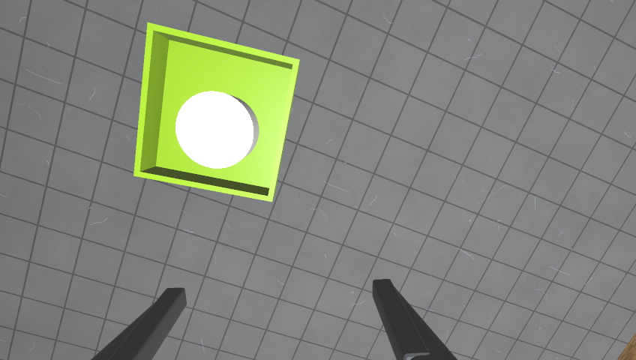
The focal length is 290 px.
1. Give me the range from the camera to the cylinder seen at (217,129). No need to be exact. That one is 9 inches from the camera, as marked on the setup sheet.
9 inches
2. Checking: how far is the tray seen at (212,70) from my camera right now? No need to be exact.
10 inches
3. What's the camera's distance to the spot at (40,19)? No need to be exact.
9 inches
